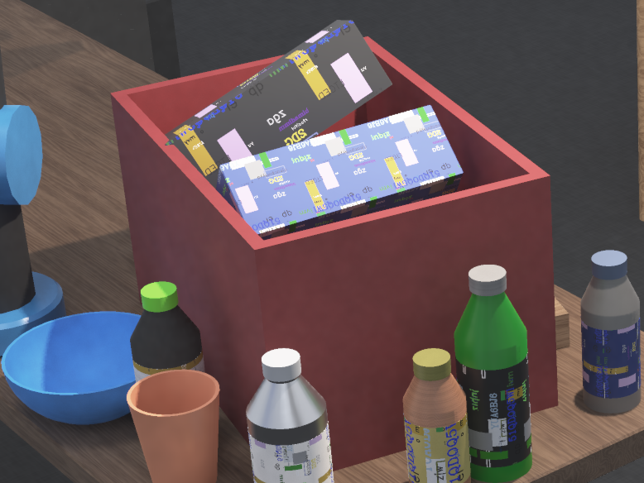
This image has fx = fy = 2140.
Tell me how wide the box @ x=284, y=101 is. 0.07m.
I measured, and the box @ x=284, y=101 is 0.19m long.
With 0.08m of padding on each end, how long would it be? 0.35m.
